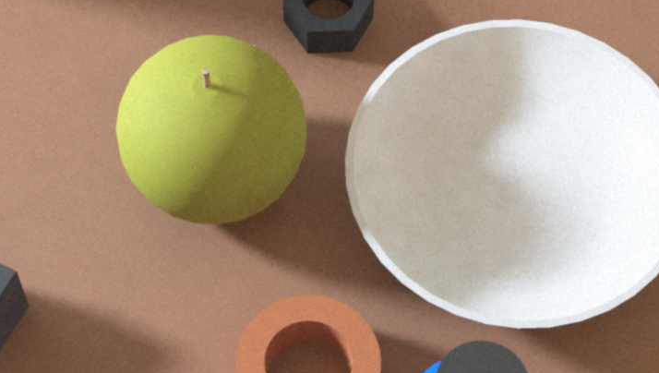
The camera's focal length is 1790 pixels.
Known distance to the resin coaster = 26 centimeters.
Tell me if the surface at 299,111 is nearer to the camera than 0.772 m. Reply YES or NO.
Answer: YES
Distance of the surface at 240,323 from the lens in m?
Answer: 0.675 m
